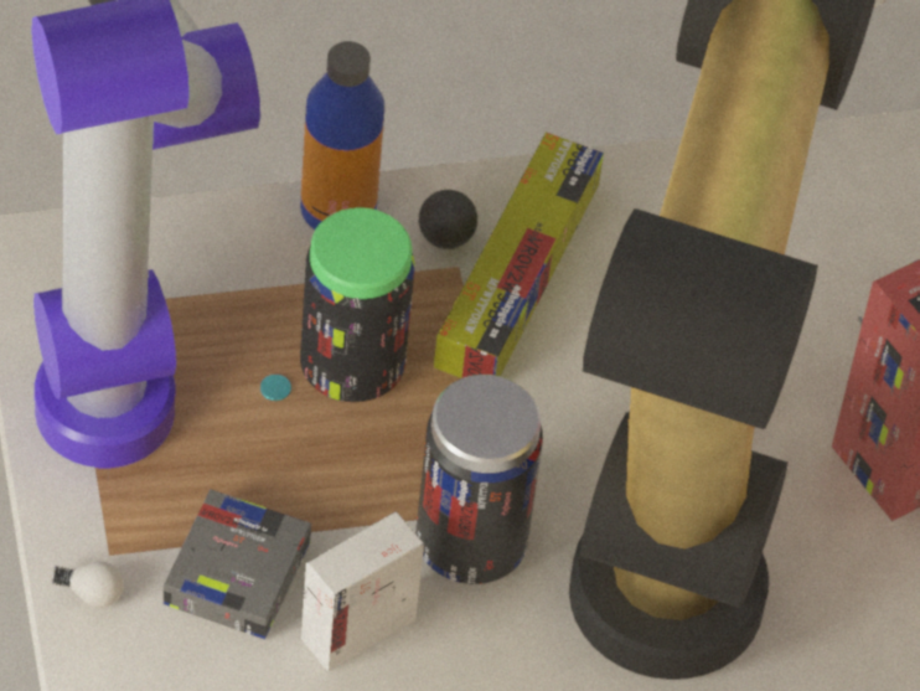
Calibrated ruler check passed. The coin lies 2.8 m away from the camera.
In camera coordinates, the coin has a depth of 2.8 m.
